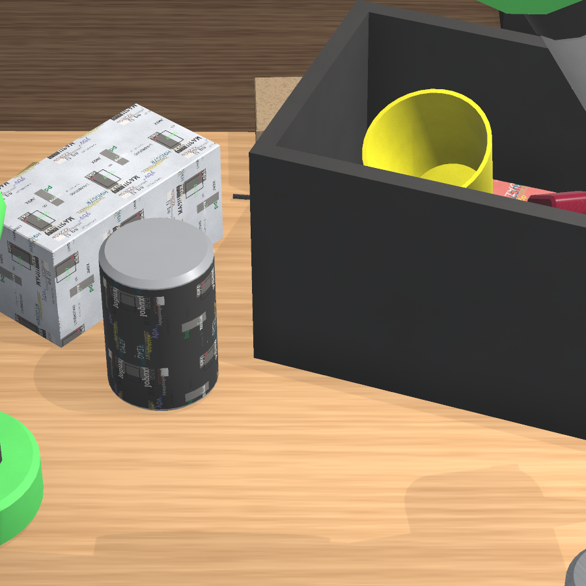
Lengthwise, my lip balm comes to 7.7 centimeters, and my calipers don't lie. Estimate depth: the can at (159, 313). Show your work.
Physical size: about 12.7 cm
Opposite edges: (154, 217), (164, 410)
Size in pixels = sqrt((164 - 154)^2 + (410 - 217)^2) = 193 px
Focal length: about 2240 px
Distance from the camera = focal length * physical size / size in pixels = 2240 * 12.7 / 193 = 147.4 cm
